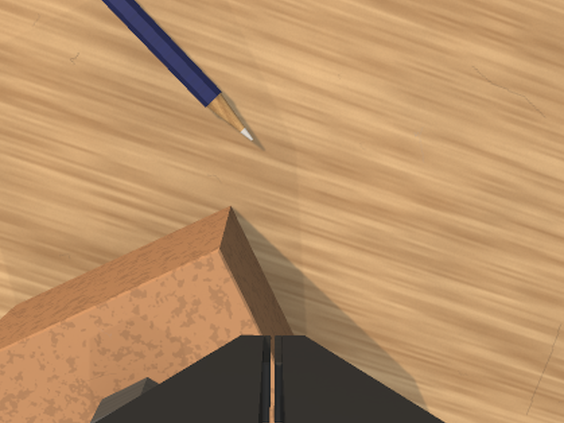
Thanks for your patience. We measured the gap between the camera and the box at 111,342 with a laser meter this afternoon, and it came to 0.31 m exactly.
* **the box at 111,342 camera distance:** 0.31 m
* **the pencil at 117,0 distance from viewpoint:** 0.37 m
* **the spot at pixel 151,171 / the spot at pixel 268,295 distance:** 0.1 m
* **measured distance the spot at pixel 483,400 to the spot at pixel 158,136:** 0.26 m
